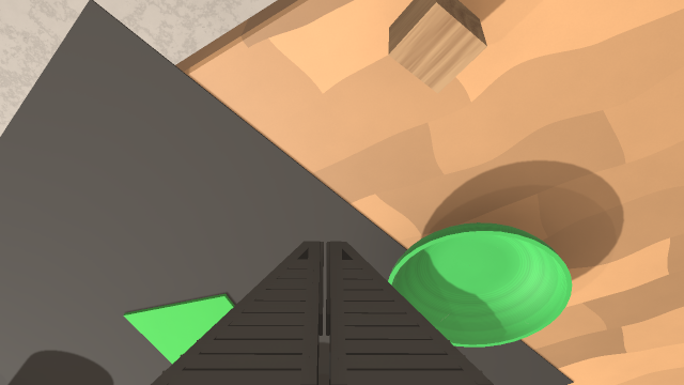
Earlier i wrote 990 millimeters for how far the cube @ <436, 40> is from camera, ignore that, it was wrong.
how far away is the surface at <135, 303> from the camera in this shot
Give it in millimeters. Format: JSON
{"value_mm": 421}
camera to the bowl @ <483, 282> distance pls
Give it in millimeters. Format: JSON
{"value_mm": 364}
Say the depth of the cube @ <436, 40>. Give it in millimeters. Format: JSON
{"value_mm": 227}
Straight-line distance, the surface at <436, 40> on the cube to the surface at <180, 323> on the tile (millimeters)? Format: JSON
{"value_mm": 318}
